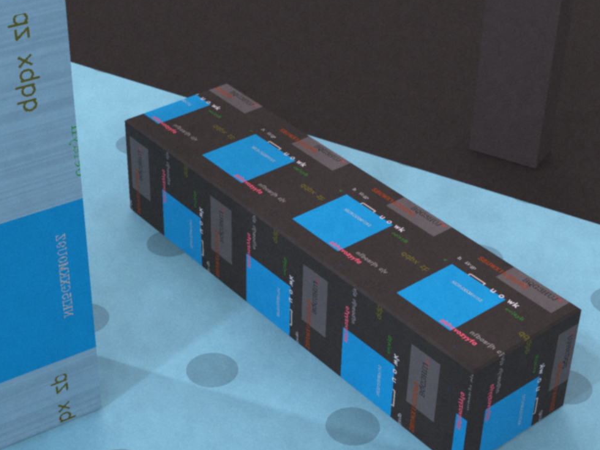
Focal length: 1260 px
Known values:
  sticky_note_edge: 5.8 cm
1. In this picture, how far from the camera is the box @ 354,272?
38.9 cm
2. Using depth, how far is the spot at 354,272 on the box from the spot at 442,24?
231 cm
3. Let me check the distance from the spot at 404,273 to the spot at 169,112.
12.6 cm
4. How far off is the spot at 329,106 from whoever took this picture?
234 cm
